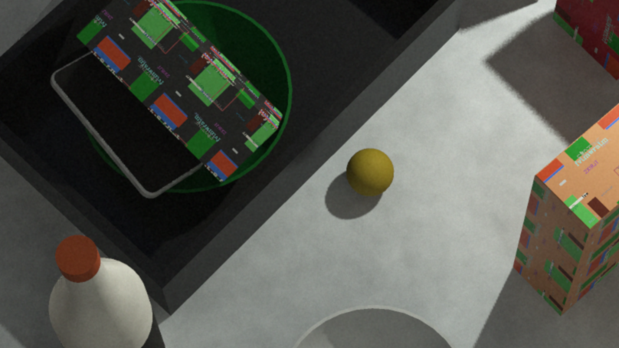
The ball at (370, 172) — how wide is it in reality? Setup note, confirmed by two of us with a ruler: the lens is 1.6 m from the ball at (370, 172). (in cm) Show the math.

Depth ≈ 160.0 cm (as stated)
Edge pixels: (346, 172), (393, 172)
Span in pixels = 393 - 346 = 47 px
Focal length ≈ 1760 px
Real span = depth × span in pixels / focal length = 160.0 × 47 / 1760 = 4.3 cm
